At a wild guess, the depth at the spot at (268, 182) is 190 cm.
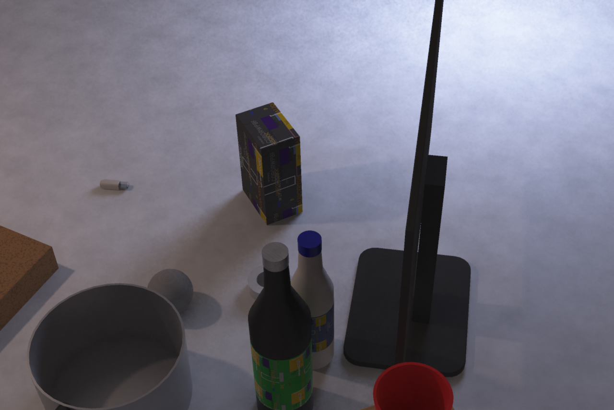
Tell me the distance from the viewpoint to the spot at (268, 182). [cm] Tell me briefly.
It's roughly 141.3 cm from the lens.

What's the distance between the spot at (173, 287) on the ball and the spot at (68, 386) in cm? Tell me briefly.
It's about 19.5 cm.

